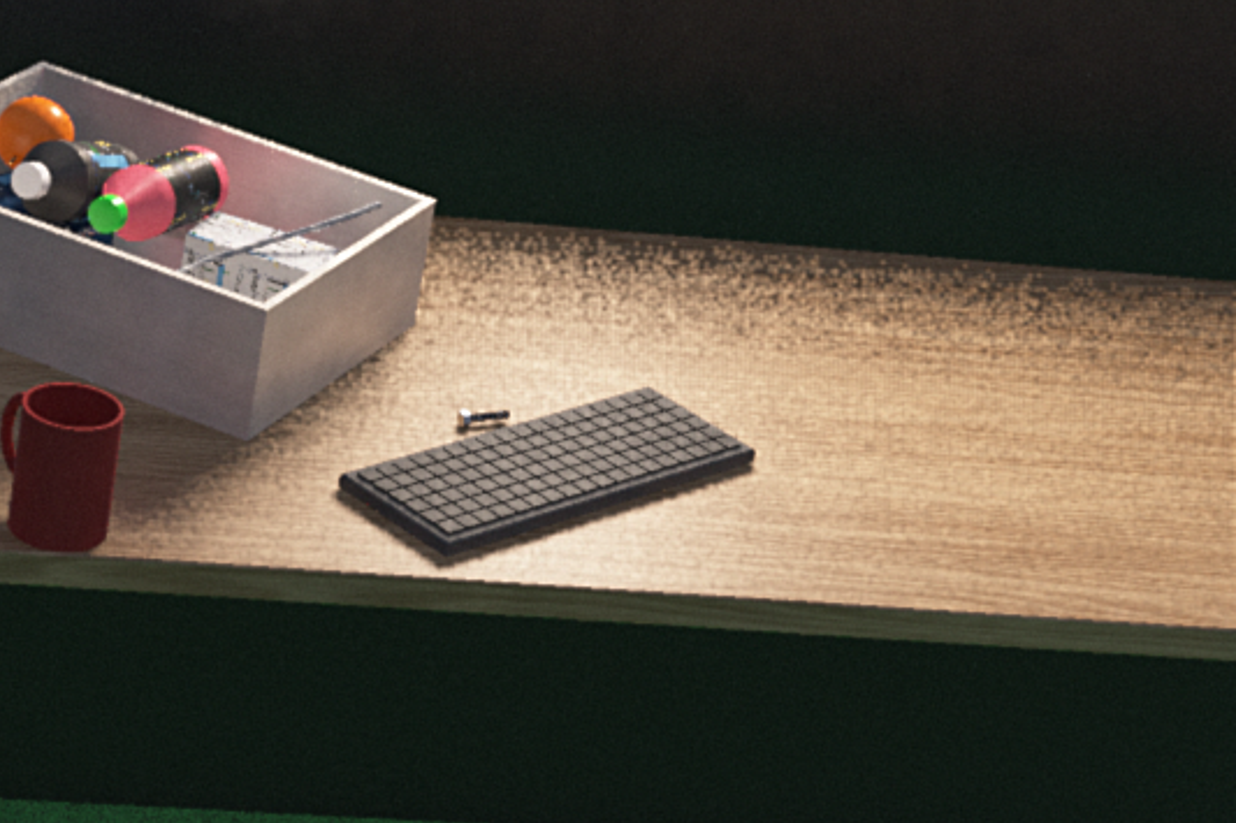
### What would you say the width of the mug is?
0.09 m

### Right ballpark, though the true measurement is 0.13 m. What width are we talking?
0.13 m

